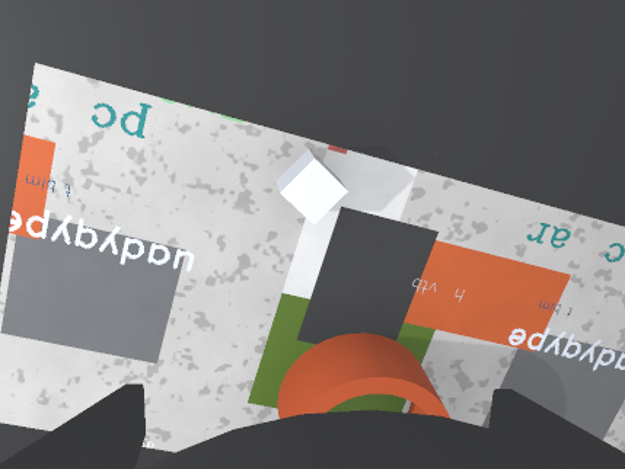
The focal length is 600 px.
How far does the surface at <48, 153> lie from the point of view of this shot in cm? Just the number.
30.4
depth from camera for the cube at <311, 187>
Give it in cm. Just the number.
30.3
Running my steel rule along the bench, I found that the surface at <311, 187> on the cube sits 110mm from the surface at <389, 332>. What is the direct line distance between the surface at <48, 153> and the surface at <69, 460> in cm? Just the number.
22.4
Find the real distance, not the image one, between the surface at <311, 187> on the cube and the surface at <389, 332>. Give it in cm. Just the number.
11
